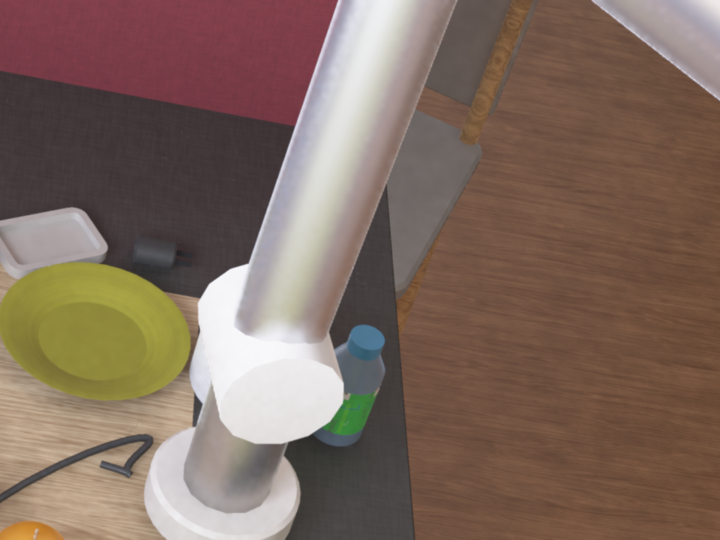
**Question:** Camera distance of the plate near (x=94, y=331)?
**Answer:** I'd say 5.7ft.

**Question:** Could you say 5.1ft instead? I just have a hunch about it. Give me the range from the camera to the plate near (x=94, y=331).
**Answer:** Roughly 5.7ft from the viewpoint.

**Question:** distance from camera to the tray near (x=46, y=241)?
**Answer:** Estimated at 5.9ft.

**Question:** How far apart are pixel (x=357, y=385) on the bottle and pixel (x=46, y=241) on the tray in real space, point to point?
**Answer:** 1.1ft

